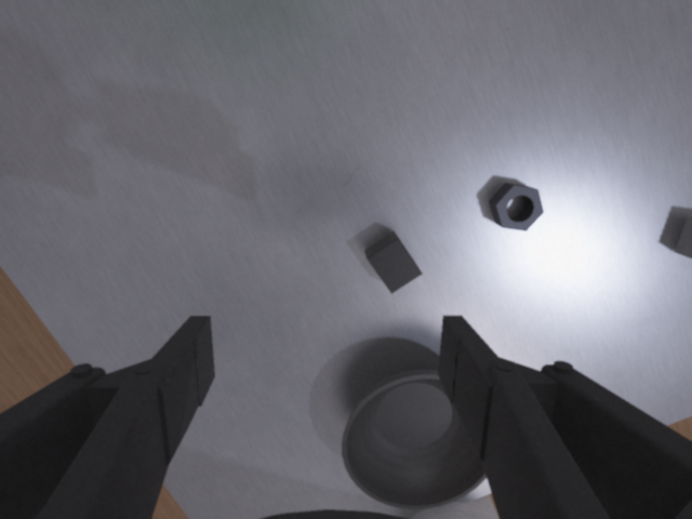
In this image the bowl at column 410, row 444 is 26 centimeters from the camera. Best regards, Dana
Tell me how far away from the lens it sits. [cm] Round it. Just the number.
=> 26
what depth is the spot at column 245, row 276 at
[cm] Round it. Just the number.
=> 23
